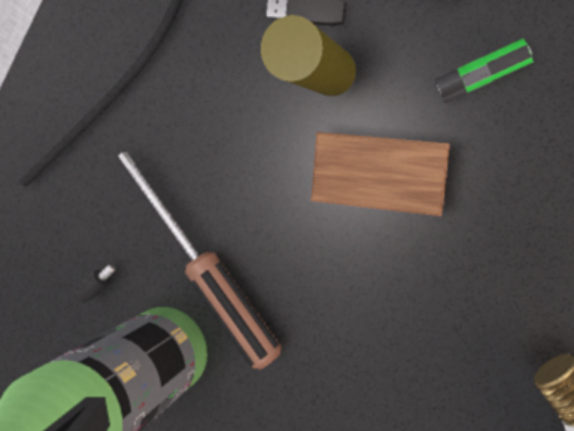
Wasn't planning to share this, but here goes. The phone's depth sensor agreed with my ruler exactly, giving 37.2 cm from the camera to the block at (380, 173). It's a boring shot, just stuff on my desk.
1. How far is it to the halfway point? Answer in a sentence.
Going by the figure you gave, it's 18.6 cm.
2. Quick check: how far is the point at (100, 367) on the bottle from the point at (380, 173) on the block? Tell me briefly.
23.5 cm
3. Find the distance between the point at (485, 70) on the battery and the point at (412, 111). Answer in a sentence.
I get 6.4 cm.
